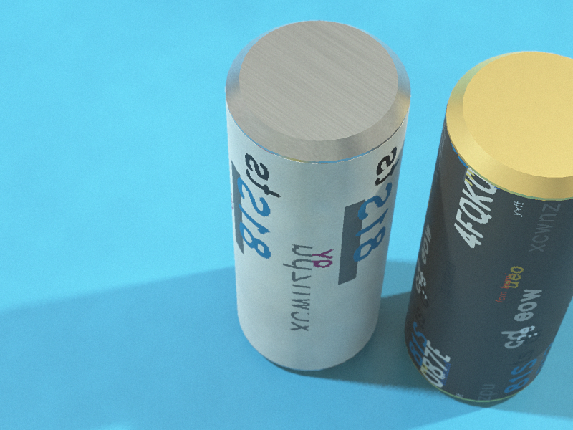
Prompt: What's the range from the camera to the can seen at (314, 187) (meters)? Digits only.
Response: 0.317

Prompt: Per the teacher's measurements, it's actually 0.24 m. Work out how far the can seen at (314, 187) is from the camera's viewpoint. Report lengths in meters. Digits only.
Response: 0.24

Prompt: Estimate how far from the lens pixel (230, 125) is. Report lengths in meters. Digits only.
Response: 0.243

